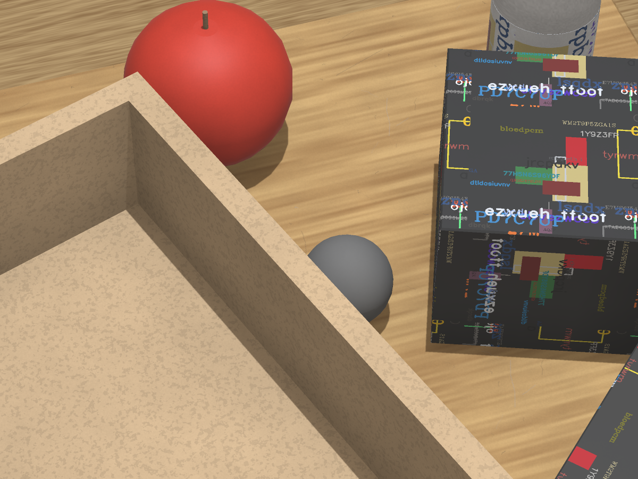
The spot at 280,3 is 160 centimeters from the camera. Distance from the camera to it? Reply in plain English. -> In camera coordinates, the spot at 280,3 has a depth of 160 centimeters.
